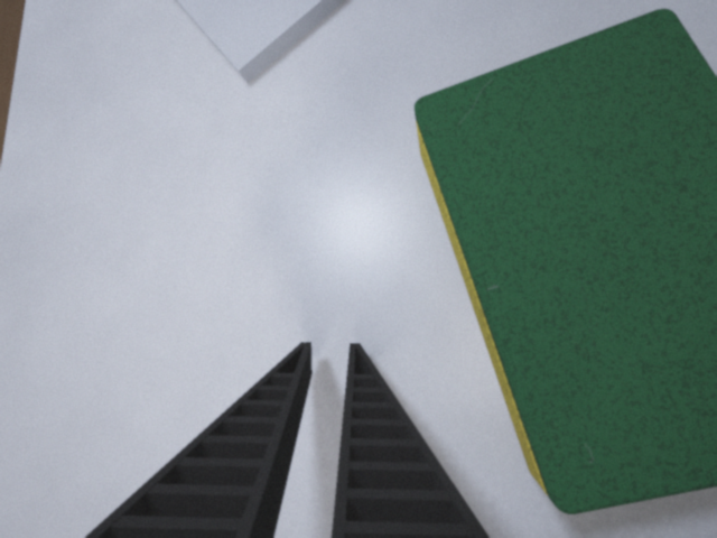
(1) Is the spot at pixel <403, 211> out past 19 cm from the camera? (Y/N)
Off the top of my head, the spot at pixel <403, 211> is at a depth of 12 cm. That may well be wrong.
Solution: N
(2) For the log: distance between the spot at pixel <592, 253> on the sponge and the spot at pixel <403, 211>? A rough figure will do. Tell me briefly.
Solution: Estimated: 6 cm.
